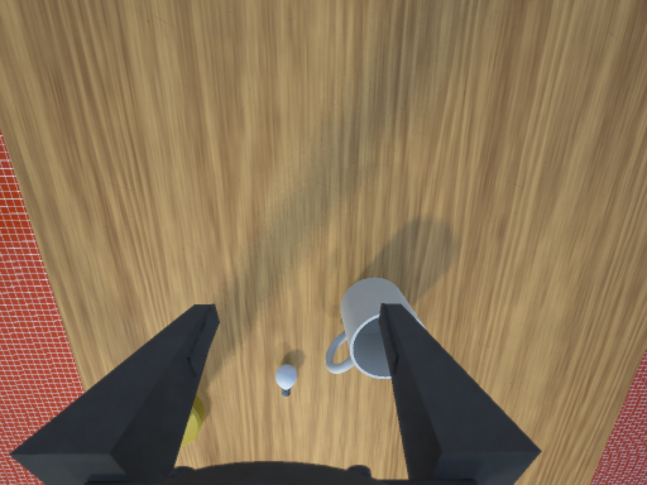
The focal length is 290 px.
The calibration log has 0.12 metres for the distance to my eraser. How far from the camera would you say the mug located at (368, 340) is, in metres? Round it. 0.35 metres
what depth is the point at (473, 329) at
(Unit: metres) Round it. 0.38 metres
